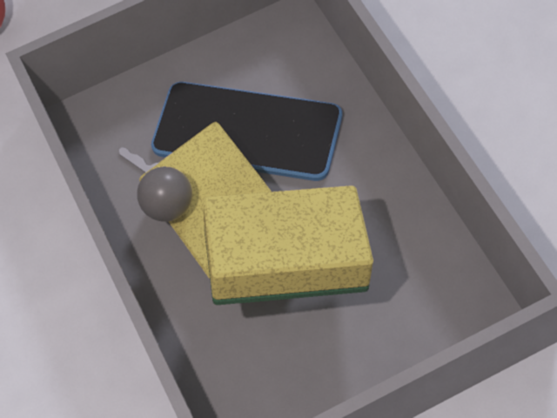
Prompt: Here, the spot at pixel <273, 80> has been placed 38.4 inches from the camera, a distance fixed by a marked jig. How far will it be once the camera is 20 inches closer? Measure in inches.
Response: 18.4

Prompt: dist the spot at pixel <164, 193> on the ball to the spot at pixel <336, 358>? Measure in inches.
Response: 6.9

